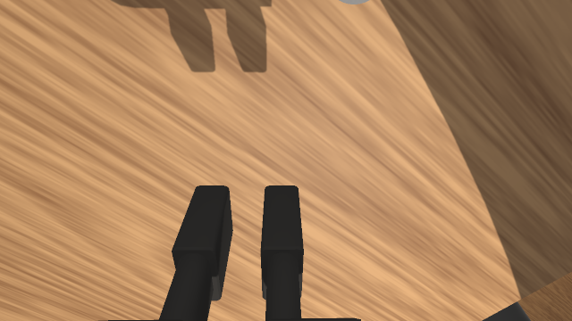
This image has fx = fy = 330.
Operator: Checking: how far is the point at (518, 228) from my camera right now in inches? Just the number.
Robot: 8.1
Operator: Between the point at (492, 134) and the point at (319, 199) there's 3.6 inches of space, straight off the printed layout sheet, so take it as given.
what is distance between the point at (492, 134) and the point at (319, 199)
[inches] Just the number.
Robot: 3.6
